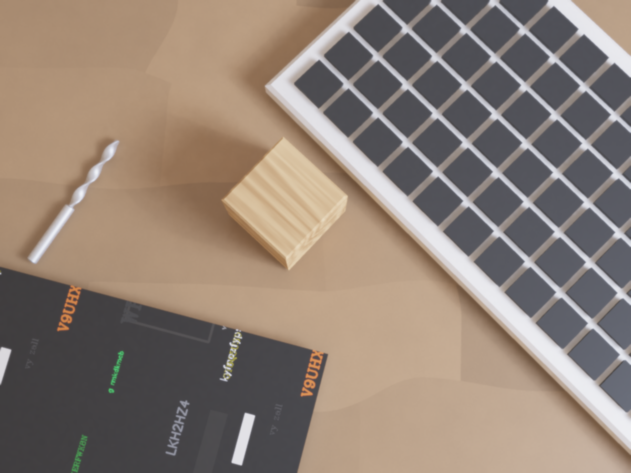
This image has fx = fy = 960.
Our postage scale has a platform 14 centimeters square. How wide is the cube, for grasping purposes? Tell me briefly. The cube measures 4 centimeters across.
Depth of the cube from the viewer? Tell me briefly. The distance between the lens and the cube is 41 centimeters.
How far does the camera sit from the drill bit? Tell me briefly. The camera sees the drill bit at a depth of 44 centimeters.
